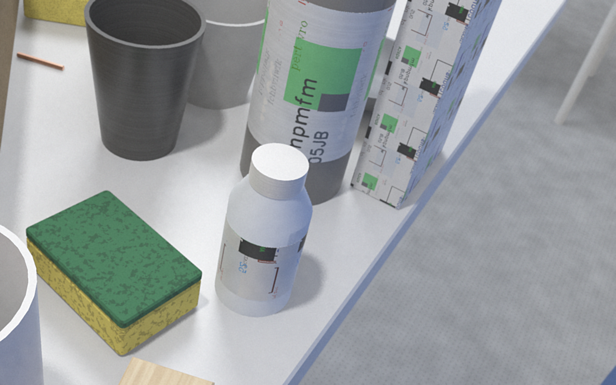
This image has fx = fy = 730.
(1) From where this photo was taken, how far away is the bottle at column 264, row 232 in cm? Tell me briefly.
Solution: The depth is 38.3 centimetres.
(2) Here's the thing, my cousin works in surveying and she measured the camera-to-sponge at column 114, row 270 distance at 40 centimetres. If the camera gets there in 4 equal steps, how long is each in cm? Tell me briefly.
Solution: It works out to 10 centimetres.
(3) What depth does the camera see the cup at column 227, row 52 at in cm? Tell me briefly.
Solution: The camera is 53.6 centimetres from the cup at column 227, row 52.
